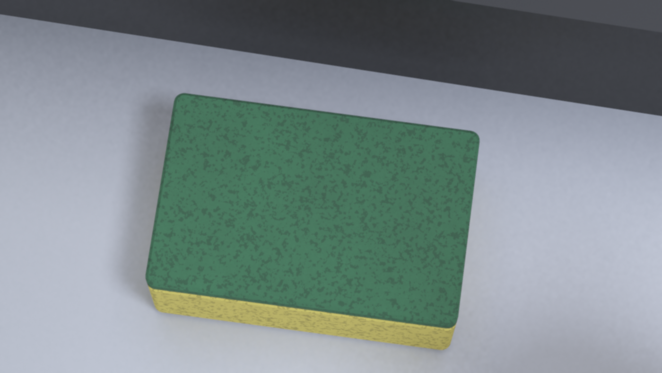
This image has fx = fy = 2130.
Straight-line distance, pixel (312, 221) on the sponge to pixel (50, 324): 9.6 centimeters.
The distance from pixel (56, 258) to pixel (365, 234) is 10.6 centimeters.
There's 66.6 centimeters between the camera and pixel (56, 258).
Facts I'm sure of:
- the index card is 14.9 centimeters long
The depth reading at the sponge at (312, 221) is 63 centimeters.
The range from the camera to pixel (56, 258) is 66.6 centimeters.
